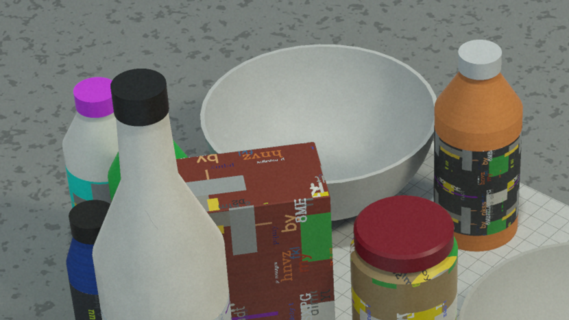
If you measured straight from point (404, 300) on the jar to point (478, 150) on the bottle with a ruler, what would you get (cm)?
17.4 cm.

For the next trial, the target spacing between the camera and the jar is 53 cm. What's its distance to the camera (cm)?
116.5 cm.

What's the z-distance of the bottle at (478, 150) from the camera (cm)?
129.4 cm.

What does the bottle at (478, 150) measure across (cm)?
6.2 cm.

